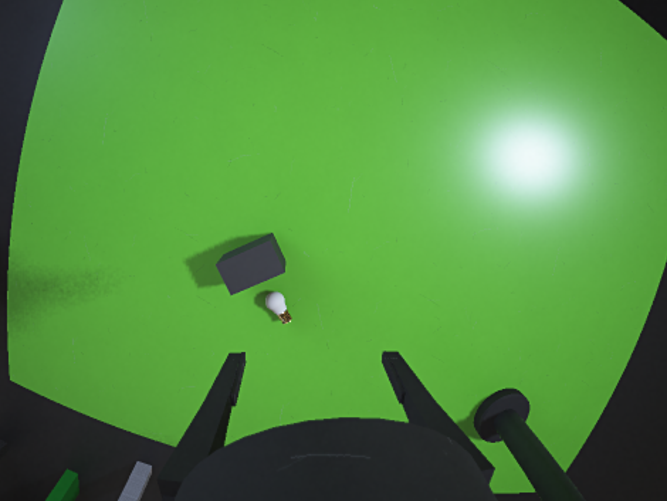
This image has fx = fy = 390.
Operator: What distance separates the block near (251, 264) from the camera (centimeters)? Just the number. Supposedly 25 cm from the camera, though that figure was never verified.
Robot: 39.3
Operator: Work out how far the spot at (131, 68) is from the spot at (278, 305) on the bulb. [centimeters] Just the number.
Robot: 33.2
